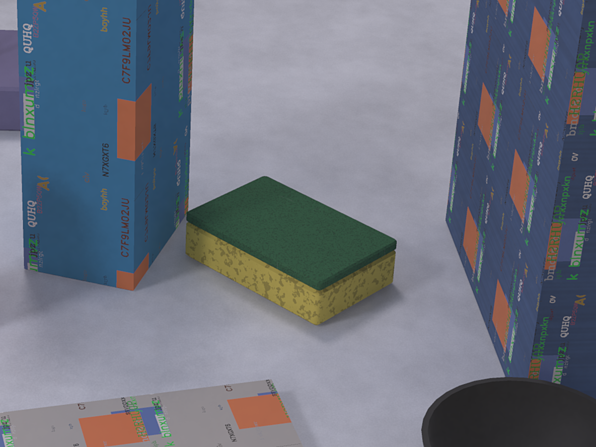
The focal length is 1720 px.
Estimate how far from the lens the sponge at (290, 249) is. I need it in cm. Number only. 94.1
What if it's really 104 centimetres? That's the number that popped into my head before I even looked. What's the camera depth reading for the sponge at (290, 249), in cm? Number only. 94.1
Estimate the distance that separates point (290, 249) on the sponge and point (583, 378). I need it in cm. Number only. 18
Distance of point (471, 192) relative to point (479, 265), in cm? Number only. 4.5
